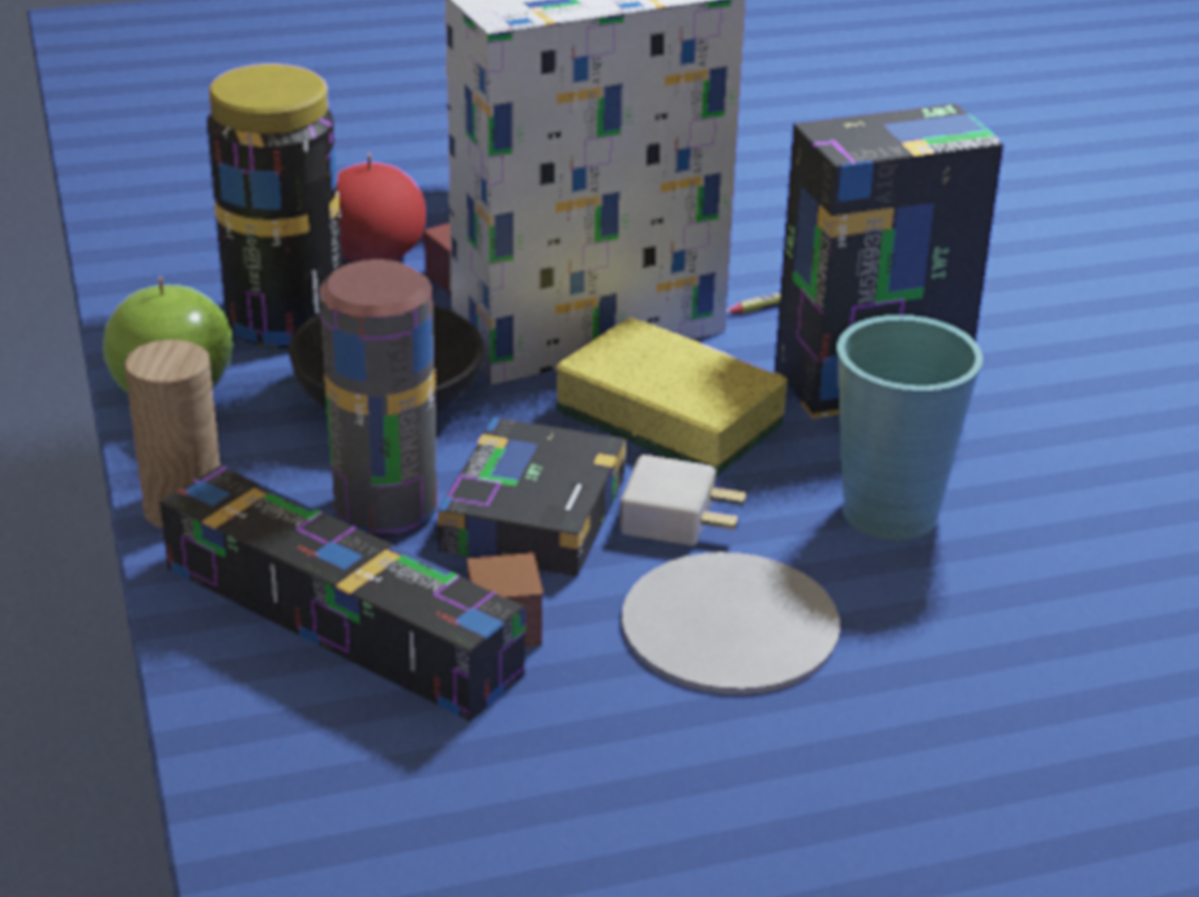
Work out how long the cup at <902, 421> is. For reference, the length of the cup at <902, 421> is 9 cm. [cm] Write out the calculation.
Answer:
Physical span = 9.0 cm (from the question)
So the length is 9.0 cm.
